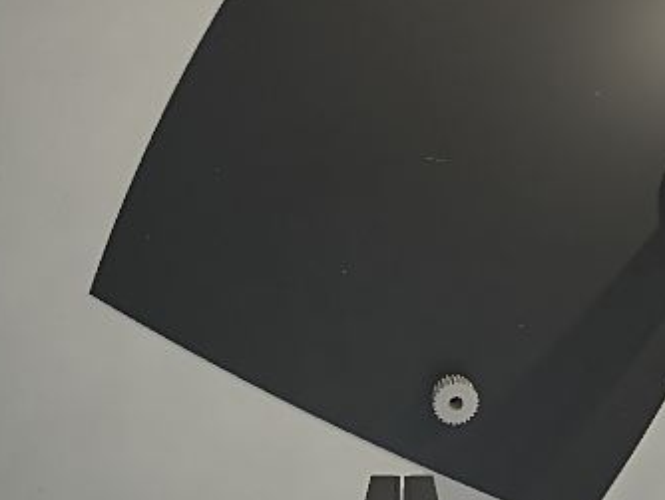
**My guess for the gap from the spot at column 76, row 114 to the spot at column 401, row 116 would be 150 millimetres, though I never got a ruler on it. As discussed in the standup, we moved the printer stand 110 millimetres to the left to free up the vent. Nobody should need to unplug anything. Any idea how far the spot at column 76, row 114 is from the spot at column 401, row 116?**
251 millimetres

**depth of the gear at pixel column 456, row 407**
341 millimetres

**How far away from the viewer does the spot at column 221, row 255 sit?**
364 millimetres

